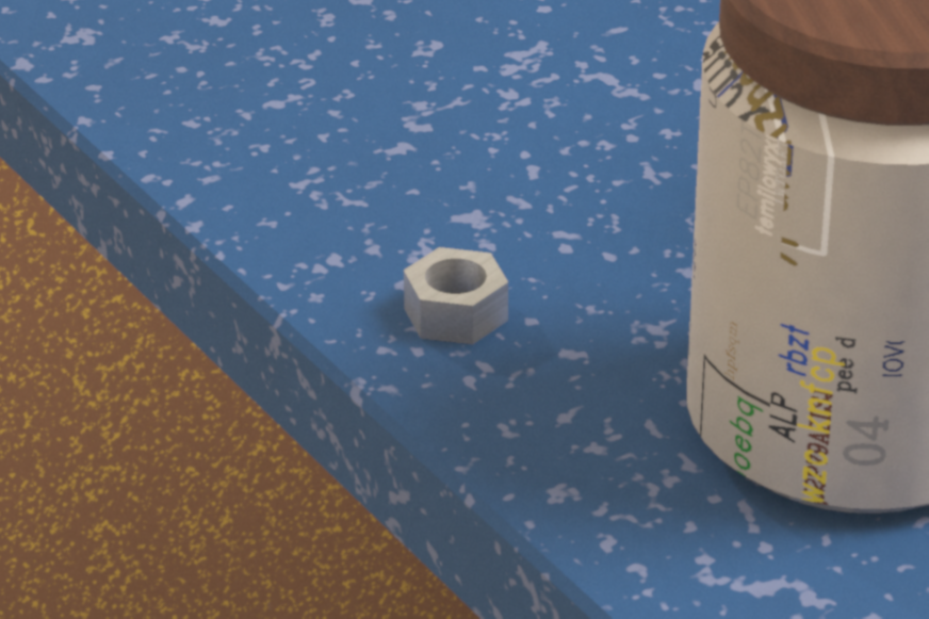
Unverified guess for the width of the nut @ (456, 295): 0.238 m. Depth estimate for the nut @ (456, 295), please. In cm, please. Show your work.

Actual size ≈ 2.2 cm
Edges: (404, 295), (507, 295)
Size in the image = 507 − 404 = 103 px
Focal length ≈ 3060 px
Depth = focal length × actual size / size in the image = 3060 × 2.2 / 103 = 65.4 cm
